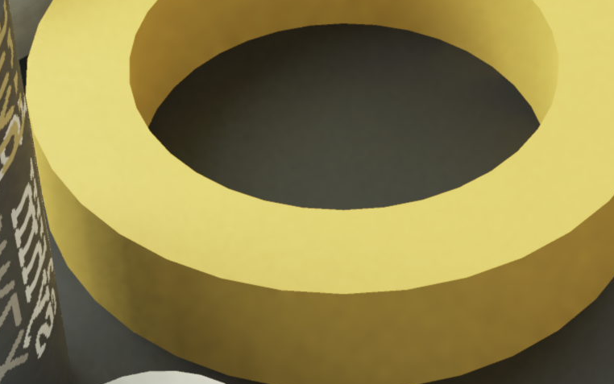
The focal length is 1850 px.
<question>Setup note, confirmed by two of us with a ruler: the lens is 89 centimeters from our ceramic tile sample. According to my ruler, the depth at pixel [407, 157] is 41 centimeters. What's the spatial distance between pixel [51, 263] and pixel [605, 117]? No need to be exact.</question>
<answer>Approx. 12 centimeters</answer>
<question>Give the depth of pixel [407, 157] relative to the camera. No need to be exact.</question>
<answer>41 centimeters</answer>
